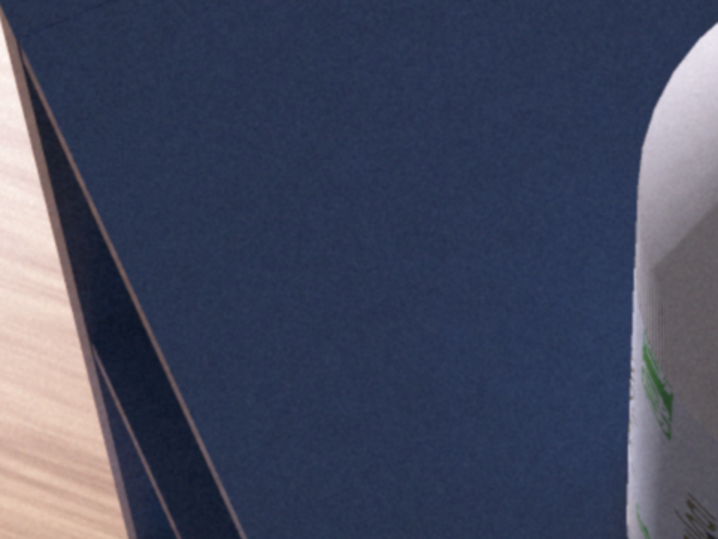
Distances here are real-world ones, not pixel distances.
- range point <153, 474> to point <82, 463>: 21 cm.
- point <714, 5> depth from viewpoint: 116 cm.
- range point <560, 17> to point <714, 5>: 3 cm.
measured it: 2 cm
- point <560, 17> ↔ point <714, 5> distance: 2 cm.
